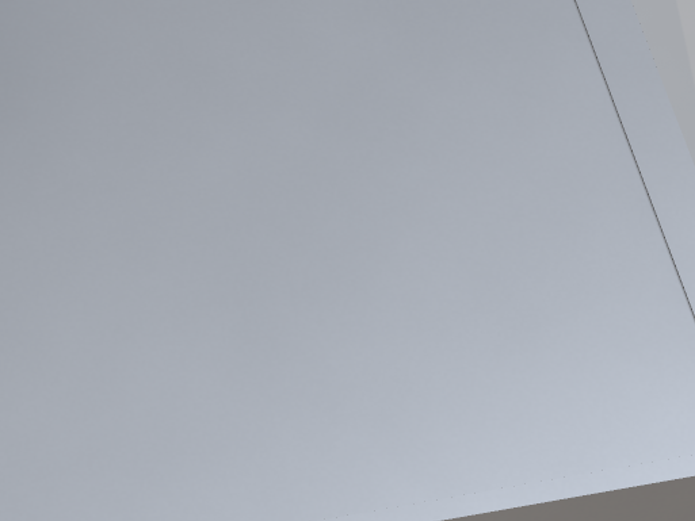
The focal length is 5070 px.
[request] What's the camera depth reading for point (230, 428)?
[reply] approximately 815mm
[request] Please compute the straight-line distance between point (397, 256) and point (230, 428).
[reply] approximately 45mm
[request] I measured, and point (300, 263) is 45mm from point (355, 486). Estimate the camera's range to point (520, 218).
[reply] approximately 852mm
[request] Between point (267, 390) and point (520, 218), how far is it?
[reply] approximately 57mm
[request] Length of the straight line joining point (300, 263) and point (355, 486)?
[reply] 45mm
